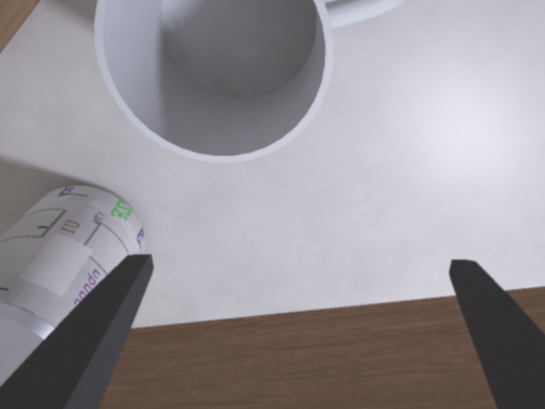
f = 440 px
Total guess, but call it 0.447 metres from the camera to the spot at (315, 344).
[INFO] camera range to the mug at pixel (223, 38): 0.236 metres
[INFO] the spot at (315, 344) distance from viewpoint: 1.674 metres
